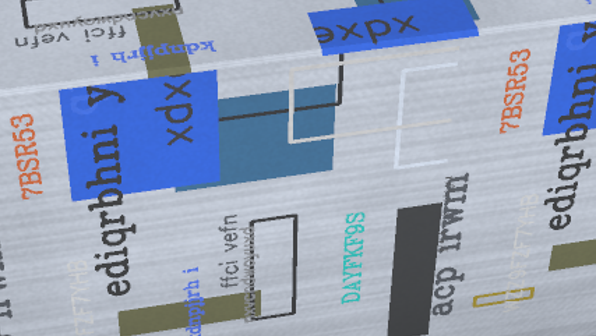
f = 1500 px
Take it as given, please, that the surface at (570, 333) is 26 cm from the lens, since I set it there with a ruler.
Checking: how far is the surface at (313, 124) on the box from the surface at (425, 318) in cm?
4.9 cm
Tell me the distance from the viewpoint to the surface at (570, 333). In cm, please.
26 cm
